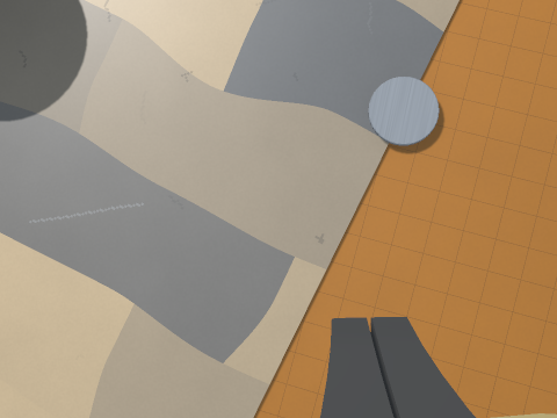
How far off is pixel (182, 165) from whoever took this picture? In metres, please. 0.183
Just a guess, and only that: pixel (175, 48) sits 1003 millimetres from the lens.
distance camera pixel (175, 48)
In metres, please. 0.186
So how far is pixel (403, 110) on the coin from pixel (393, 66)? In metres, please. 0.014
